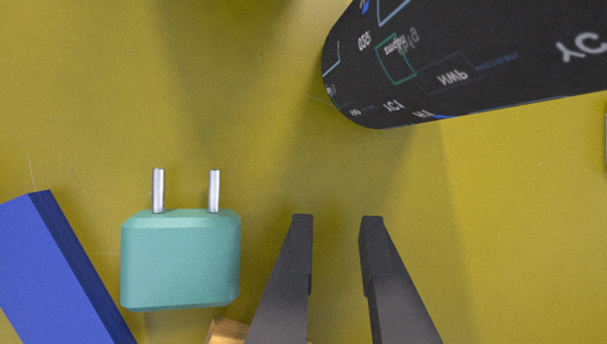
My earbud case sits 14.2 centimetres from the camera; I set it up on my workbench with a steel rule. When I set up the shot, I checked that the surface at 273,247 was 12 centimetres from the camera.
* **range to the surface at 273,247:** 12 centimetres
